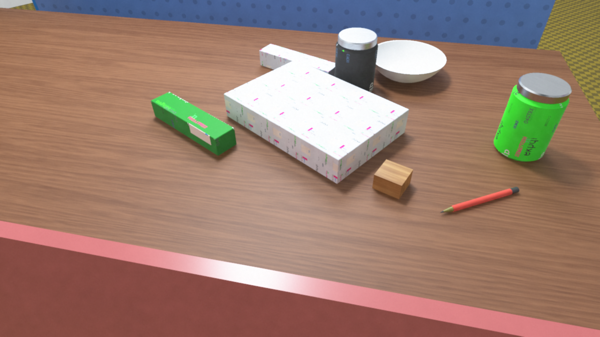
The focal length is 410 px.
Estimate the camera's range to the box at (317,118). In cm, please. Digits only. 71.2
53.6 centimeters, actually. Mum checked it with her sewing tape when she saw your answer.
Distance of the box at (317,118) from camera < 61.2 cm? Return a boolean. true
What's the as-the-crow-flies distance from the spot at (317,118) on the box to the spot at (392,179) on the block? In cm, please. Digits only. 13.2
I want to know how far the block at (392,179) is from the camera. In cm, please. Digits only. 47.1
